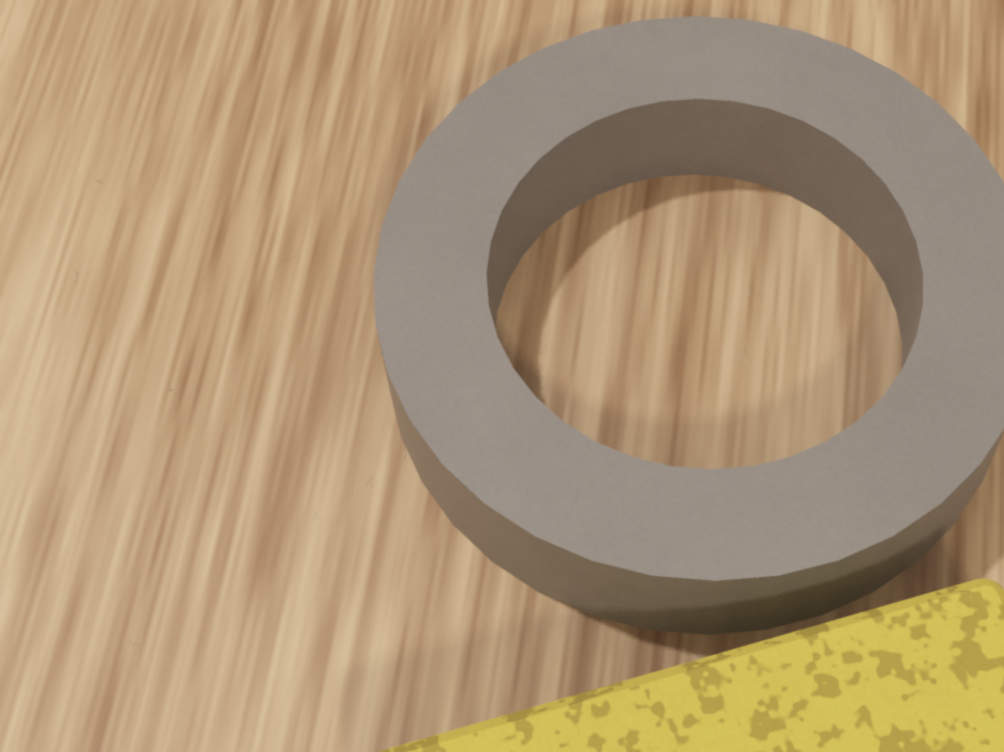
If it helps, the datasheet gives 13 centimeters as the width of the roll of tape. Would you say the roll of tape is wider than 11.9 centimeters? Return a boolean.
True

